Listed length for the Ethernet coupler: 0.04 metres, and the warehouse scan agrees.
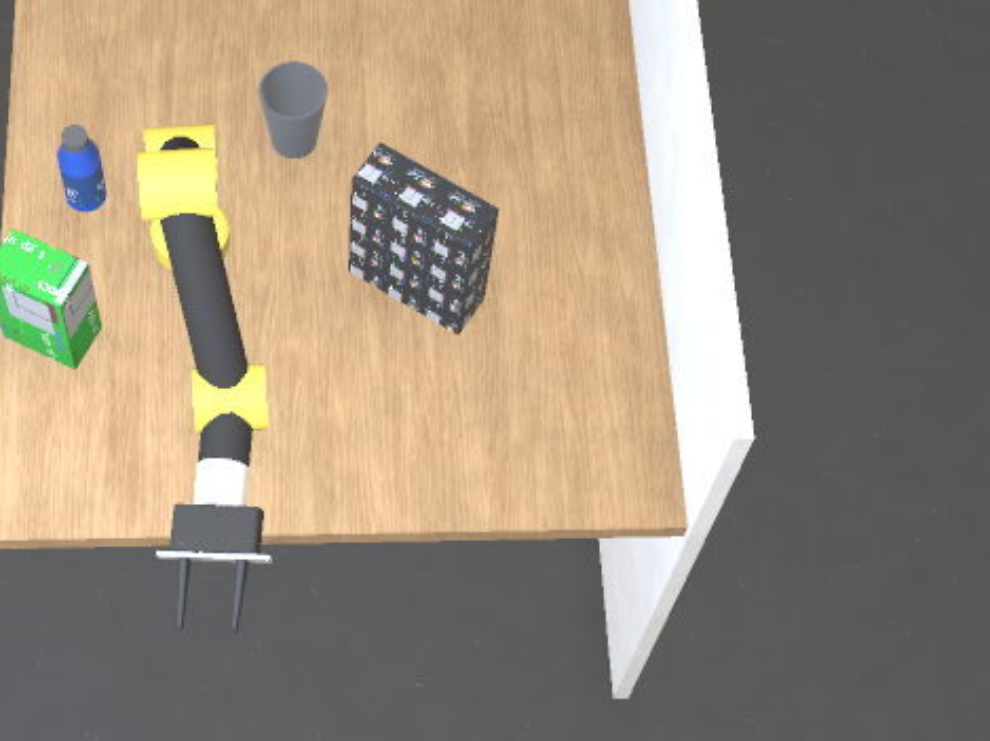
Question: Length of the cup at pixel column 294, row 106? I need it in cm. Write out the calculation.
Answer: Depth: about 233.5 cm
Endpoints: (293, 62), (293, 157)
Apparent size = 157 - 62 = 95 px
Focal length: about 1980 px
Actual size = depth * apparent size / focal length = 233.5 * 95 / 1980 = 11.2 cm
